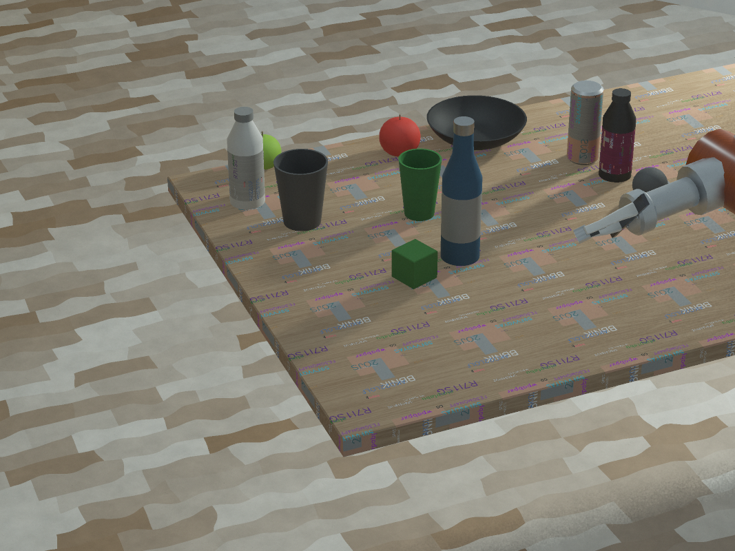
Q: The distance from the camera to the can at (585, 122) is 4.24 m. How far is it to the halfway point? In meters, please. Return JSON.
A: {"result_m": 2.12}
